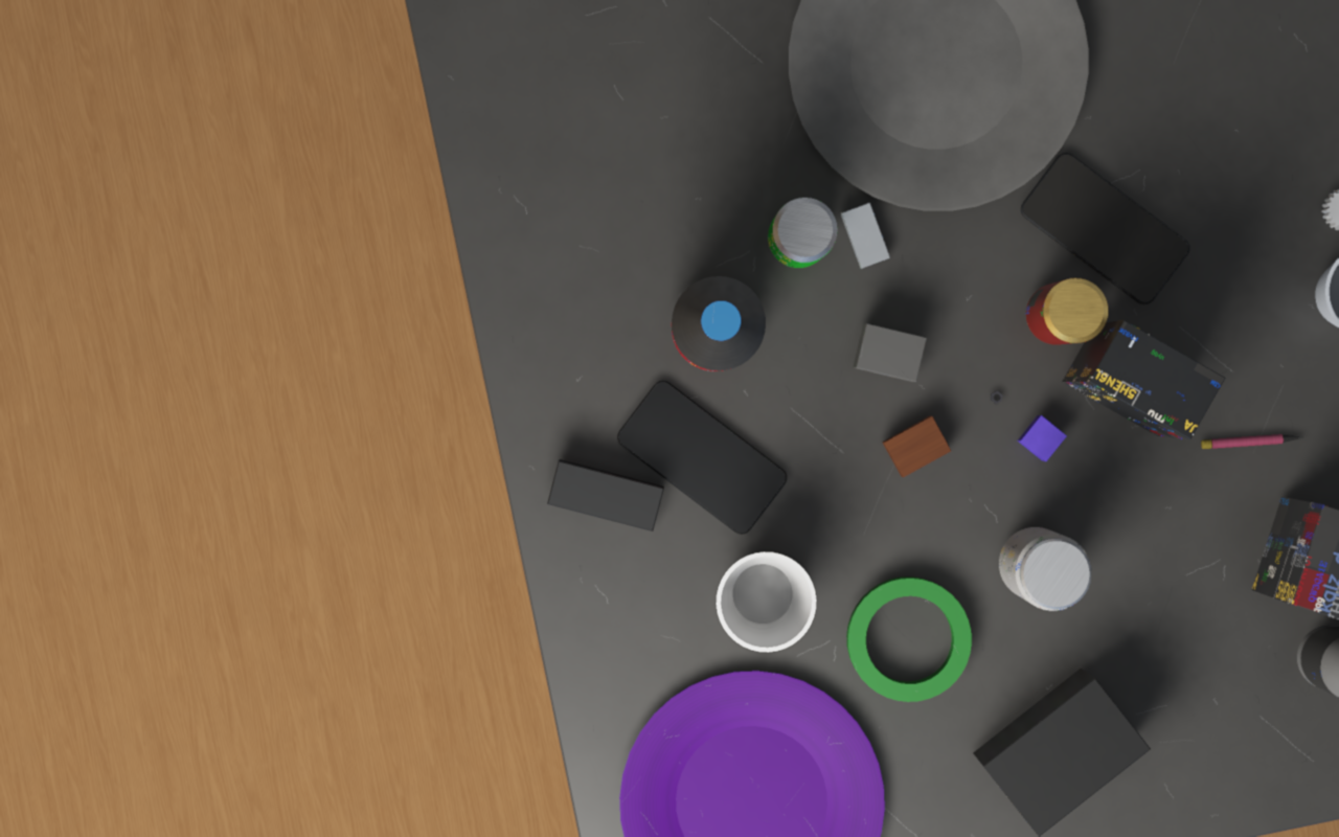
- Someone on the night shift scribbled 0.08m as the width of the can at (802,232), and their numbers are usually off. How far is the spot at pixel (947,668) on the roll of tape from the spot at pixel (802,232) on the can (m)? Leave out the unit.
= 0.41
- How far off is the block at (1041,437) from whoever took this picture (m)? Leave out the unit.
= 2.63
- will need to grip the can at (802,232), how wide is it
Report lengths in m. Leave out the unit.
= 0.06
